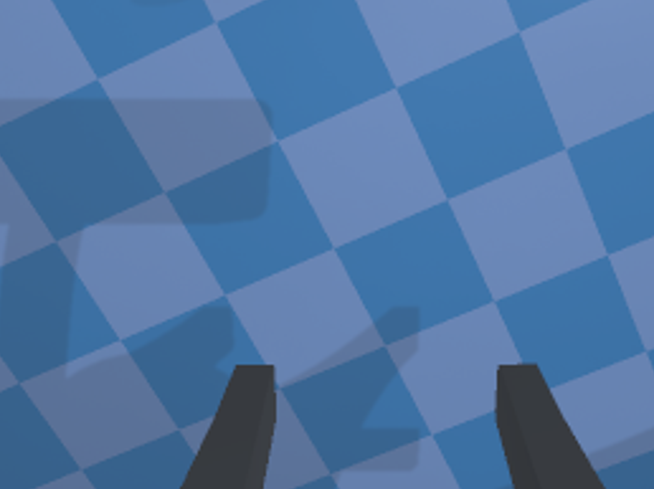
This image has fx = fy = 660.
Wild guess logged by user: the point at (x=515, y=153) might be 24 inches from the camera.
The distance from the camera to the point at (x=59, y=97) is 5.7 inches.
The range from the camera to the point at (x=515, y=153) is 5.6 inches.
